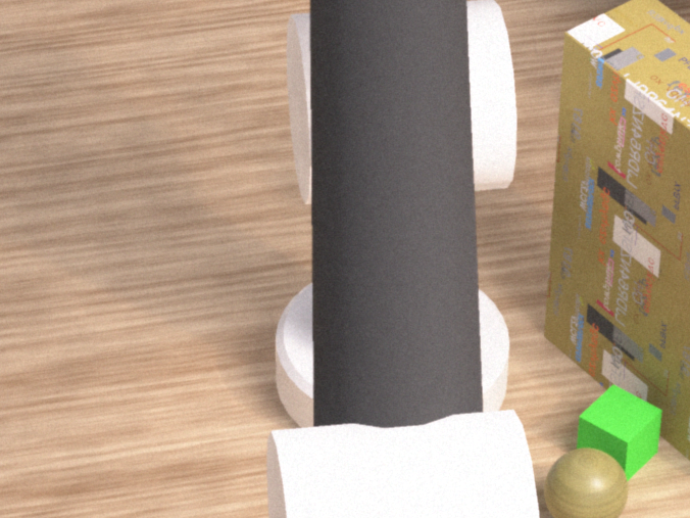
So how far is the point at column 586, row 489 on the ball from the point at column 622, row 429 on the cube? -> 0.05m
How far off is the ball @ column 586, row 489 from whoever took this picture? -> 1.84m
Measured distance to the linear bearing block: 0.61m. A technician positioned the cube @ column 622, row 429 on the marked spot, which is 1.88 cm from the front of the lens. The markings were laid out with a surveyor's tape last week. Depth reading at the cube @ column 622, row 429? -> It looks closer to 1.88m, so I'd double-check that 1.88 cm.
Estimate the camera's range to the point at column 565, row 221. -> 1.91m
